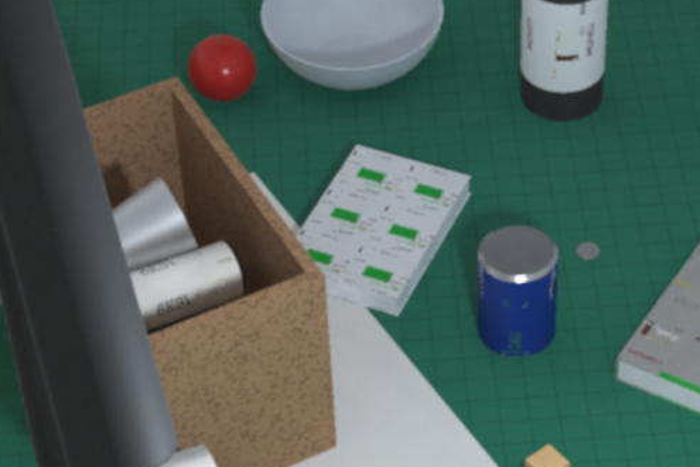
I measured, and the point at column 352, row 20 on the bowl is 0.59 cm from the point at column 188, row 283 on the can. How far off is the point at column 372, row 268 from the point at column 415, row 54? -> ~0.28 m
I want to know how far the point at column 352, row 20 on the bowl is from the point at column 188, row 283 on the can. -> Roughly 0.59 m. The 0.59 cm figure must have the wrong number or unit.
